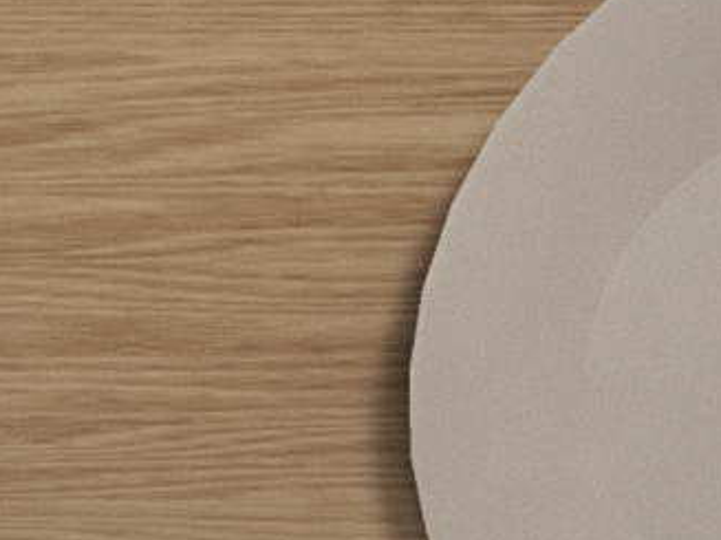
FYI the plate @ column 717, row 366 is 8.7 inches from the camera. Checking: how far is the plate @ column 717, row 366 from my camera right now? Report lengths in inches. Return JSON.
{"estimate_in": 8.7}
